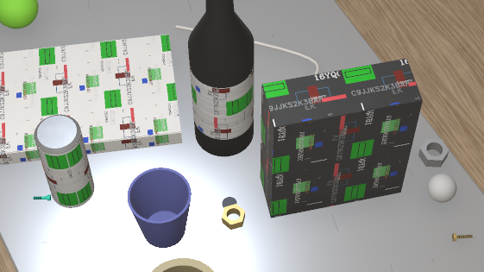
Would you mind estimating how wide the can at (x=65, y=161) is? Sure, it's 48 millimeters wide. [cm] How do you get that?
Real size = 4.8 cm (your figure)
So the width is 4.8 cm.
